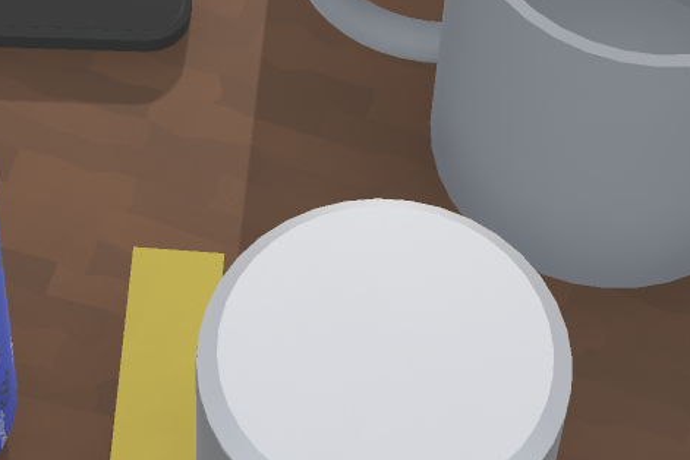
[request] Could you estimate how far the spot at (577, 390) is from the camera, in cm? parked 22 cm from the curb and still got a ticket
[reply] approximately 73.5 cm
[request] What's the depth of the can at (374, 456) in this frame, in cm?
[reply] approximately 60.2 cm
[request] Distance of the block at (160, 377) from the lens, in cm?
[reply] approximately 71.1 cm
